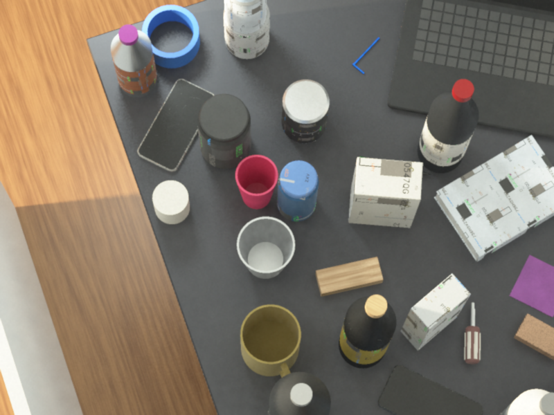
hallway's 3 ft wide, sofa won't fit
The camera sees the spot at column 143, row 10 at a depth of 11 ft.
